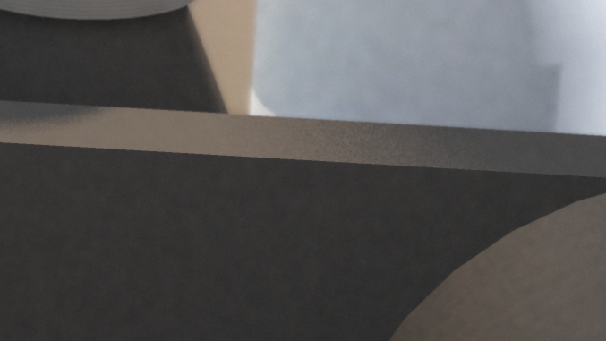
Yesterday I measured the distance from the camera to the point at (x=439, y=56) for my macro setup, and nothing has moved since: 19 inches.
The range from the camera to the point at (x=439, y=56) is 19 inches.
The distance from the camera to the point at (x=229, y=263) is 14.1 inches.
